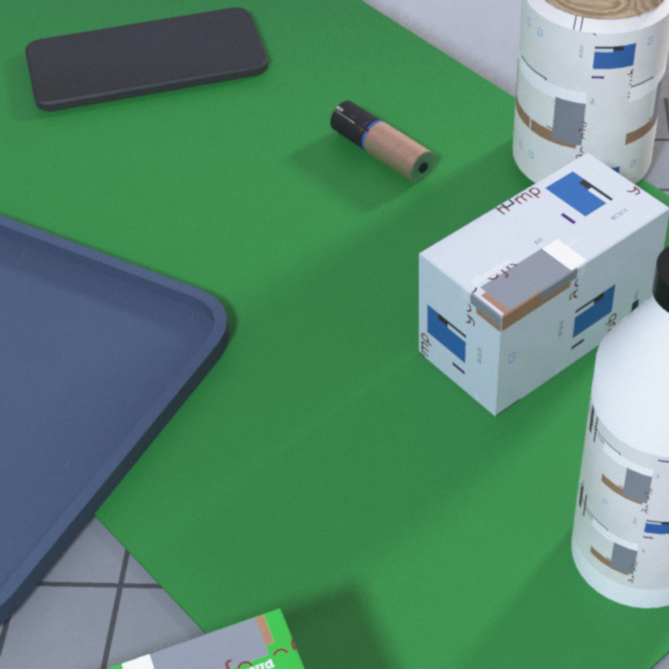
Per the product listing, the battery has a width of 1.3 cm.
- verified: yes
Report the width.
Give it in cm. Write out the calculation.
Real size = 1.3 cm (from the question)
No estimate is needed, so the answer is 1.3 cm.
